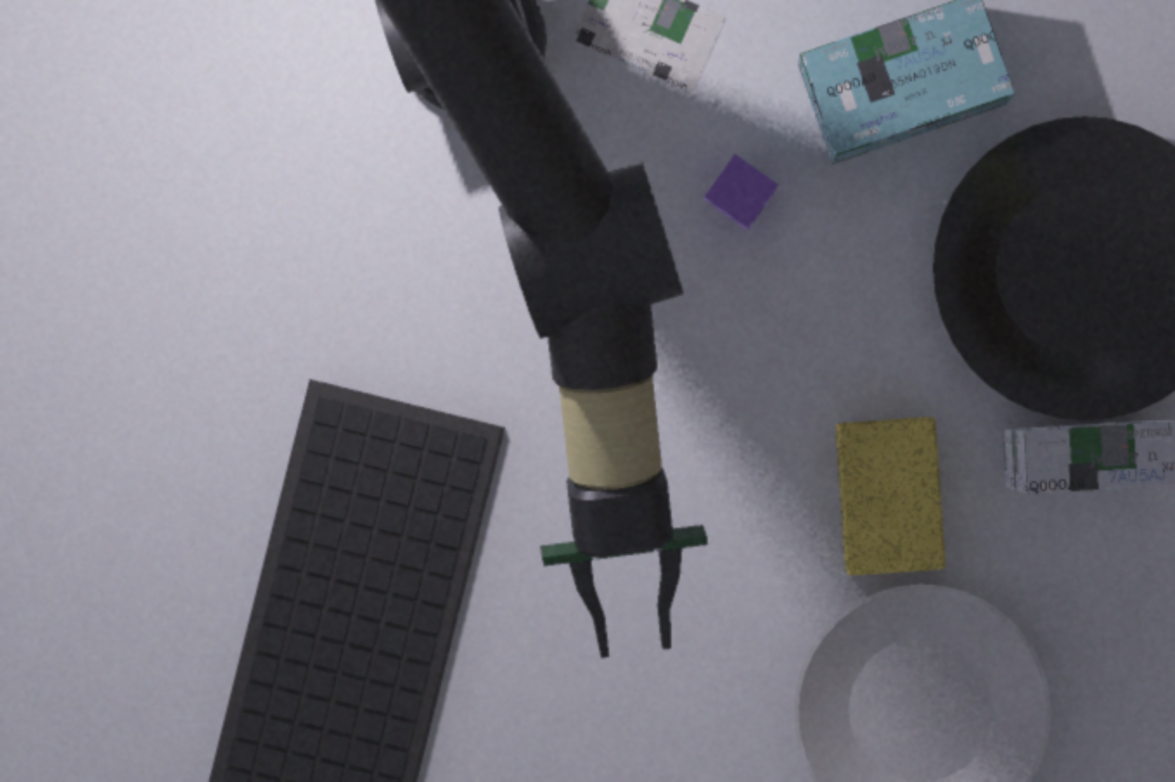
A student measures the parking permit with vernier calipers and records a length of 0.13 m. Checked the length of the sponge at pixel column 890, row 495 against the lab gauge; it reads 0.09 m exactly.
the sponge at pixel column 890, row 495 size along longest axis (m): 0.09
